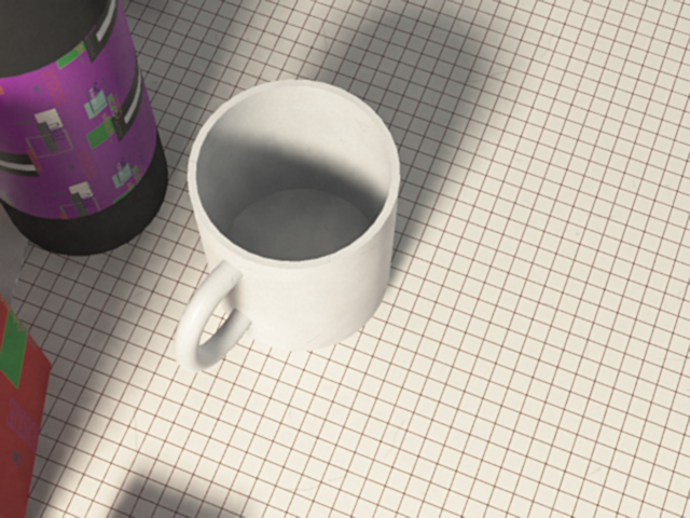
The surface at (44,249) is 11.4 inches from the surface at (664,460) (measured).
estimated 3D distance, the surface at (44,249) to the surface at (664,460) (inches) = 11.4
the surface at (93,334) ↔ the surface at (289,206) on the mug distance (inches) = 4.1
